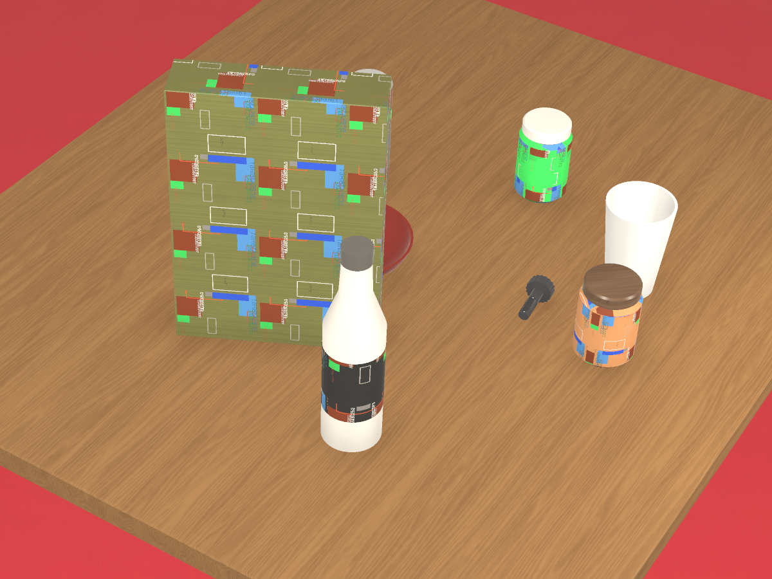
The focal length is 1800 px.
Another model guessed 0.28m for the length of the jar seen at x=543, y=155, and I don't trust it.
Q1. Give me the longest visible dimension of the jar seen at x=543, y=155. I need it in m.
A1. 0.11

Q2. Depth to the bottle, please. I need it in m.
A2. 1.66

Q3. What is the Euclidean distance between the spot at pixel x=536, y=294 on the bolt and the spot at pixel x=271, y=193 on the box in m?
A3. 0.33

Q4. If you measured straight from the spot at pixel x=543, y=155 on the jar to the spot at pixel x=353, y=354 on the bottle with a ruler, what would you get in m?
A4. 0.45

